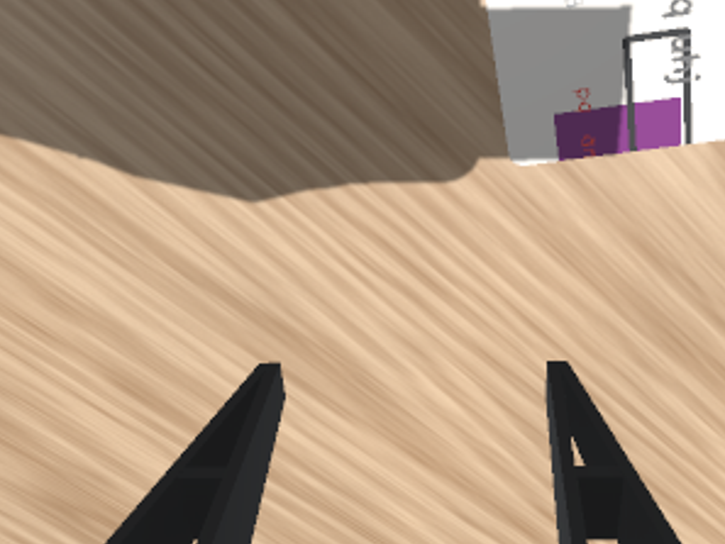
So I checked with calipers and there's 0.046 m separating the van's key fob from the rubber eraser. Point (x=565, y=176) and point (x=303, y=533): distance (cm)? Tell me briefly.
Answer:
Around 14.2 cm.
